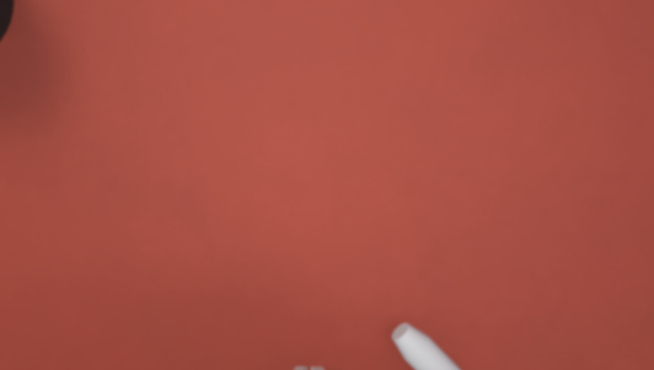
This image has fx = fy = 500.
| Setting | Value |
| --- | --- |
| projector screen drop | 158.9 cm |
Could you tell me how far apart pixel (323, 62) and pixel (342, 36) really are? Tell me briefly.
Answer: approx 0.8 cm
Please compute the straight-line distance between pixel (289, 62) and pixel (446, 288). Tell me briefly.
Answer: It's about 7.8 cm.
